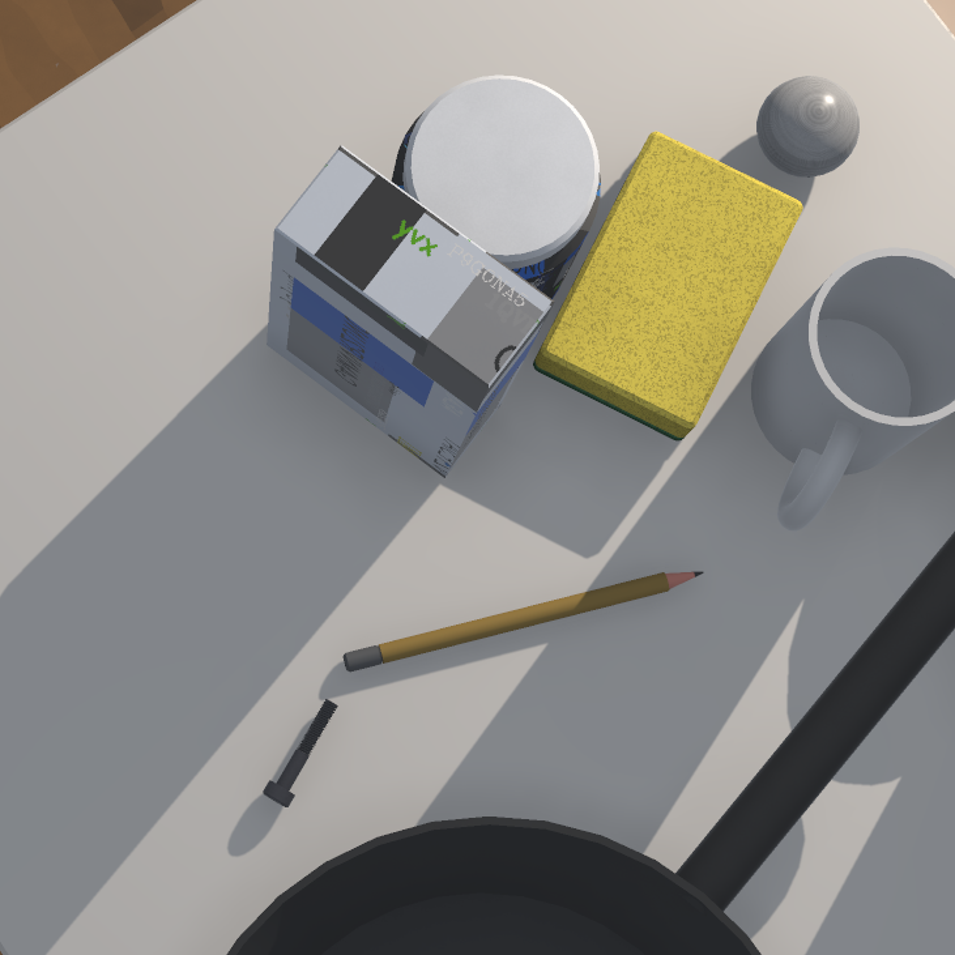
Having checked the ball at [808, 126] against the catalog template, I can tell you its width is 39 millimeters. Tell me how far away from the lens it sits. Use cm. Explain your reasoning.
Actual size = 3.9 cm (from the question)
Edge pixels: (757, 126), (858, 126)
Size in the image = 858 - 757 = 101 px
Focal length ≈ 2560 px
Depth = focal length · actual size / size in the image = 2560 · 3.9 / 101 = 98.9 cm
